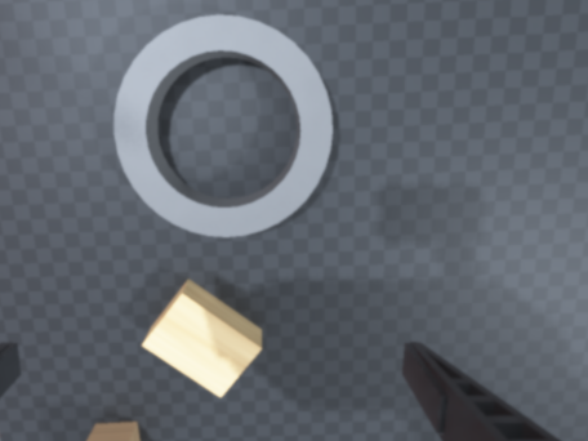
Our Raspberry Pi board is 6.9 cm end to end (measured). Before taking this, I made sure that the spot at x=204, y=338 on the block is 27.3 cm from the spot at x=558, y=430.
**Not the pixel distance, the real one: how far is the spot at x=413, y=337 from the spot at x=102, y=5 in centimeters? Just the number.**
29.6

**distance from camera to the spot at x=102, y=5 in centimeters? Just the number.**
23.2

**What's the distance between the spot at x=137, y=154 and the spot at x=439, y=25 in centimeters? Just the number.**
19.5

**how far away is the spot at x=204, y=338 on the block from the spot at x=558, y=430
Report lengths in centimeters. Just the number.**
27.3

